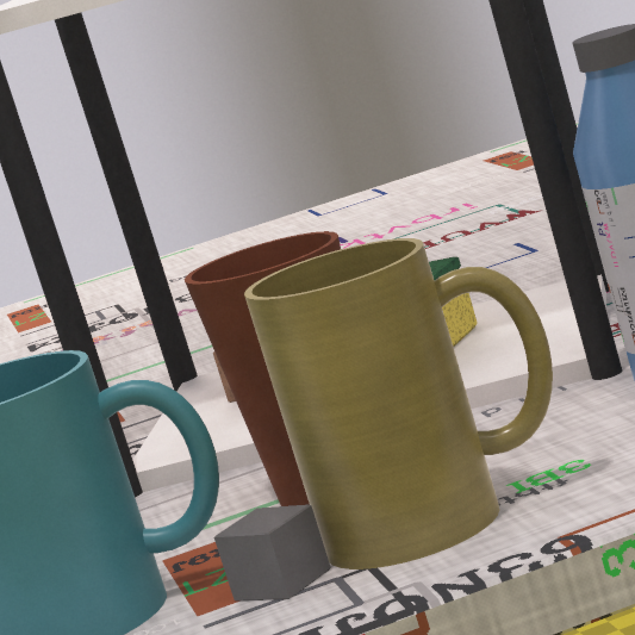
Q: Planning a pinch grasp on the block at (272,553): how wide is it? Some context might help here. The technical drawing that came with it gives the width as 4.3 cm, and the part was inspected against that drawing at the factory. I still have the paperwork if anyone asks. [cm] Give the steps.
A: True size = 4.3 cm (given)
So the width is 4.3 cm.
